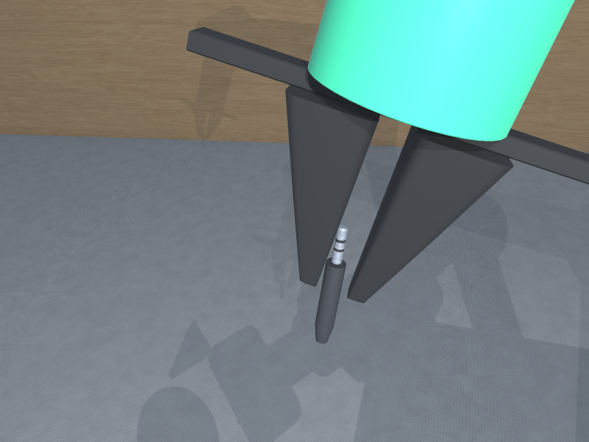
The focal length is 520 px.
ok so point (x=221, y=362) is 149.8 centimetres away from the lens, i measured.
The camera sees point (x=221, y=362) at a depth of 149.8 centimetres.
